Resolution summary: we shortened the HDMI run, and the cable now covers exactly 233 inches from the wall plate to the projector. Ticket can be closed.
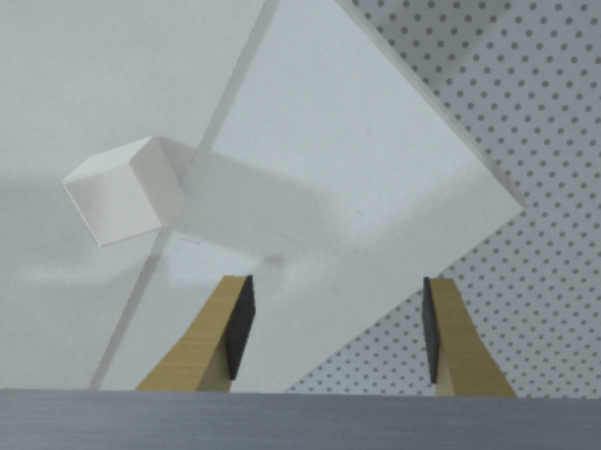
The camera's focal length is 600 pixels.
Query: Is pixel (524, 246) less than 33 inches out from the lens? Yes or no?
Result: no
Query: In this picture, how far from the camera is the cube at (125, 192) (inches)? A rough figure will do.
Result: 9 inches
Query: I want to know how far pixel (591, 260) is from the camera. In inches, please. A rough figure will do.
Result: 40 inches
